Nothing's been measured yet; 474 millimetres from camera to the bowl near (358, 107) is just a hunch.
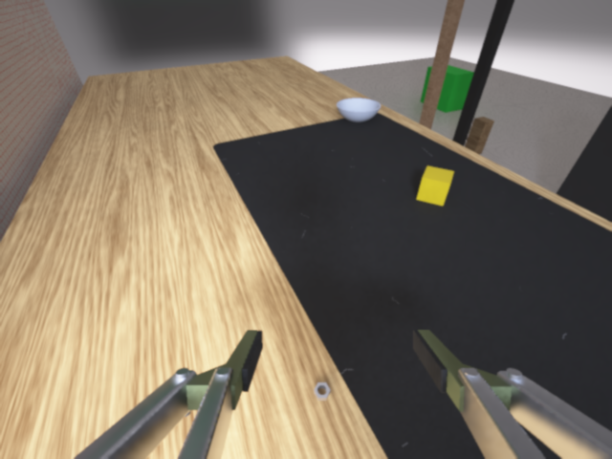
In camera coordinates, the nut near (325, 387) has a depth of 203 millimetres.
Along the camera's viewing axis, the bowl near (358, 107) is 601 millimetres out.
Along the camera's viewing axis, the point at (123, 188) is 406 millimetres out.
